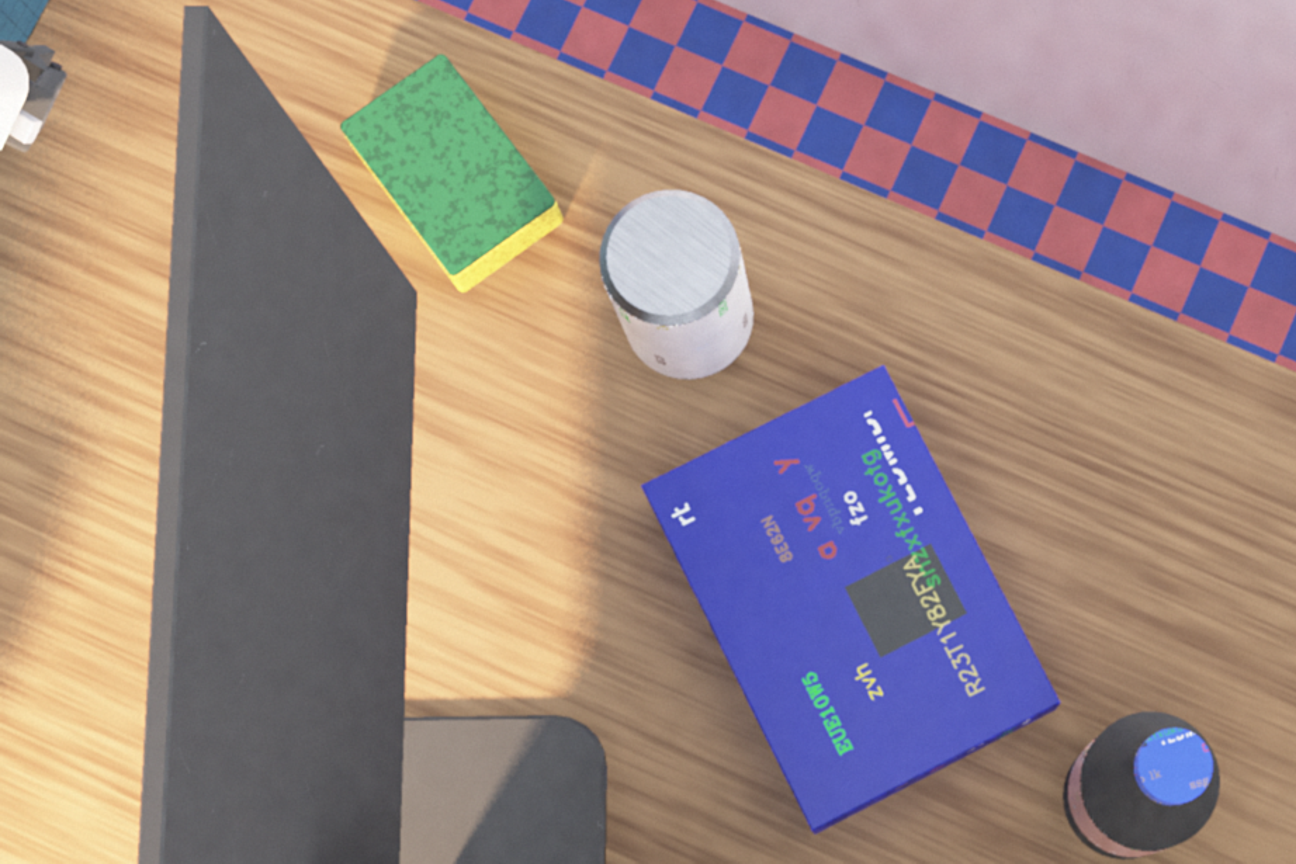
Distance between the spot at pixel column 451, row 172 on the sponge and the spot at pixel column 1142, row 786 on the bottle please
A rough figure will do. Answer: 49 centimetres.
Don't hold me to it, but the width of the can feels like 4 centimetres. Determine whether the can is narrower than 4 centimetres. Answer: No.
